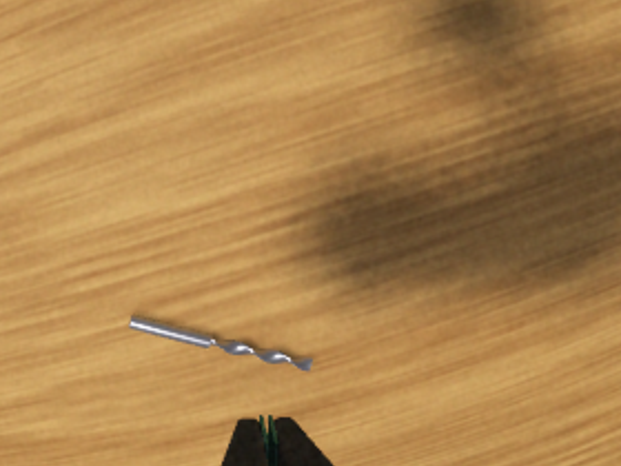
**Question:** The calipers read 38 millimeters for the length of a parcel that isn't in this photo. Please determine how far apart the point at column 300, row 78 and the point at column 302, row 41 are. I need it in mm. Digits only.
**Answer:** 14

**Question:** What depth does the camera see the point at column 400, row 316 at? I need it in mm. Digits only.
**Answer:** 268

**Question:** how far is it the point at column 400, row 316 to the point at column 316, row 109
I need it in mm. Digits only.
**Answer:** 93

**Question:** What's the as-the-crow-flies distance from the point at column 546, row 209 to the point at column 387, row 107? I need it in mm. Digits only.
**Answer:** 81

